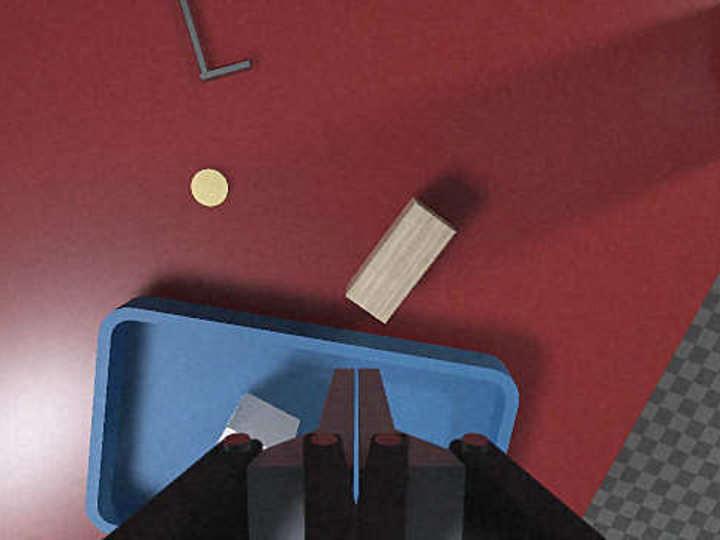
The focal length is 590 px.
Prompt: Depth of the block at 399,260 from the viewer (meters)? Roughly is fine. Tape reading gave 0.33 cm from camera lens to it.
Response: It looks closer to 0.33 metres, so I'd double-check that 0.33 cm.

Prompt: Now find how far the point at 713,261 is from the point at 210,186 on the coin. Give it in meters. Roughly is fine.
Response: Close to 0.3 metres.

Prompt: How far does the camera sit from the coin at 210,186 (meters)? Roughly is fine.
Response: Approximately 0.35 metres.

